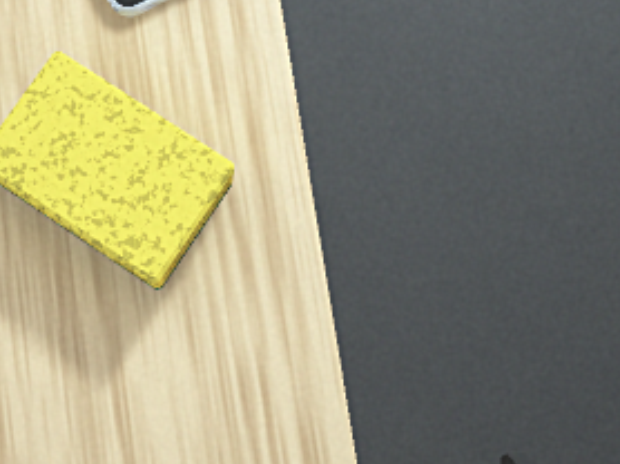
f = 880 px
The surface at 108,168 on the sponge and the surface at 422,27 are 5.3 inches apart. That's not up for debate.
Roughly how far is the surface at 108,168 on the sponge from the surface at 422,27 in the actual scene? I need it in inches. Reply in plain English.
As the crow flies, the surface at 108,168 on the sponge to the surface at 422,27 is 5.3 inches.
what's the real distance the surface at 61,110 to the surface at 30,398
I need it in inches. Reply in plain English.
In the real scene, the surface at 61,110 and the surface at 30,398 are separated by 4.1 inches, point to point.
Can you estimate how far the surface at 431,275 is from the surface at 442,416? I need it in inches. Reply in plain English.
Measured point to point, the surface at 442,416 and the surface at 431,275 are 2 inches apart.
